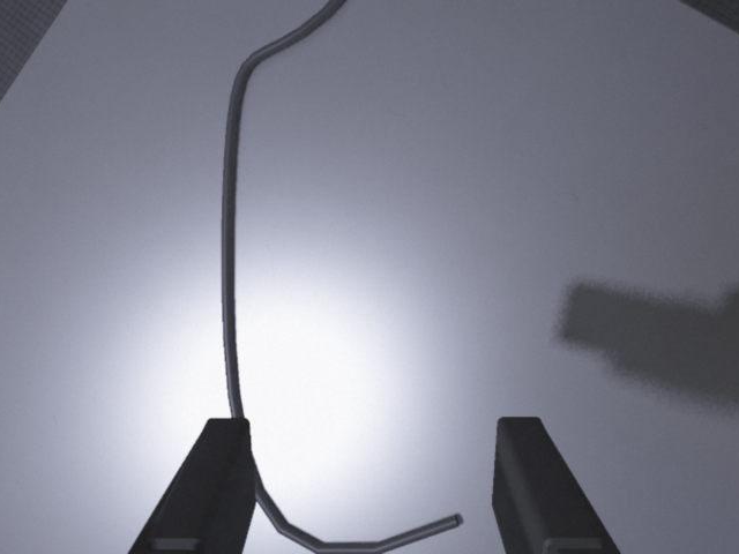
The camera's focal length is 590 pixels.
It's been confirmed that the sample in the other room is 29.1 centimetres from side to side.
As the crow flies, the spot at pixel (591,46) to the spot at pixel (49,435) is 33.7 centimetres.
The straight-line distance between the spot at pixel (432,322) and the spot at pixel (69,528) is 21.8 centimetres.
